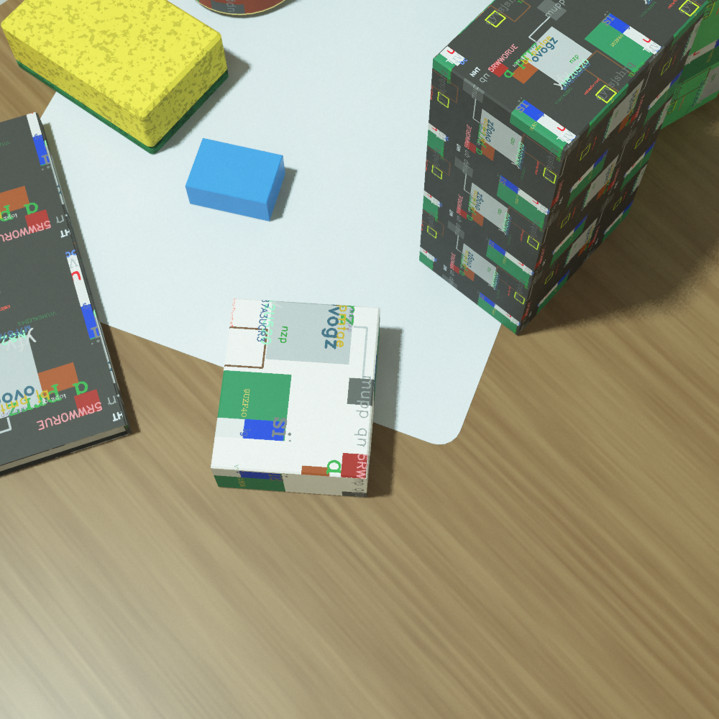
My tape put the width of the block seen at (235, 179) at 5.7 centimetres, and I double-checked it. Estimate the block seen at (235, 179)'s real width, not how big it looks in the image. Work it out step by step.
Physical size = 5.7 cm, as given
Answer: 5.7 cm
